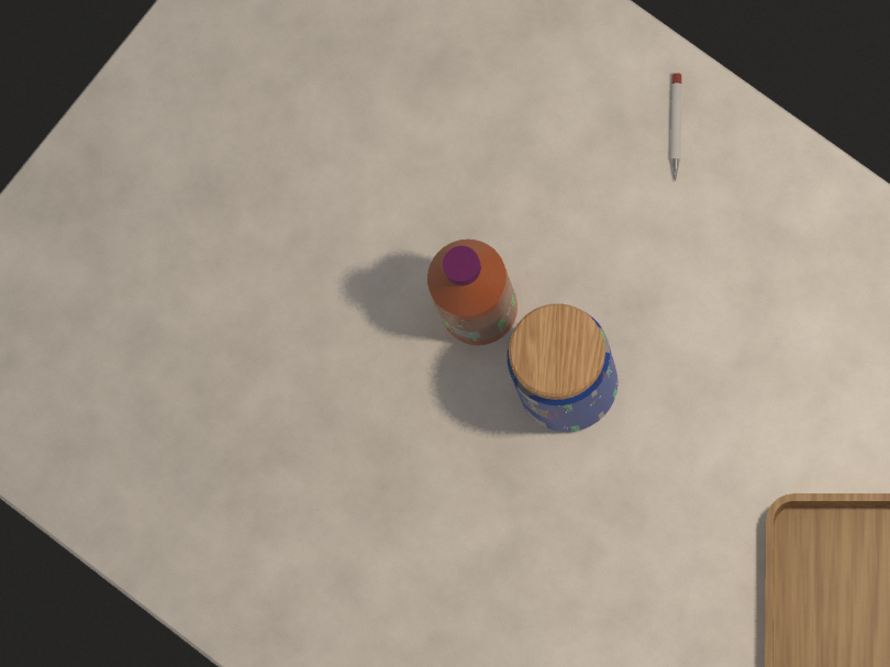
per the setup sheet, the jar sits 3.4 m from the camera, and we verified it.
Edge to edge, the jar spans 0.09 m.
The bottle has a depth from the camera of 3.43 m.
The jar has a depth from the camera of 3.4 m.
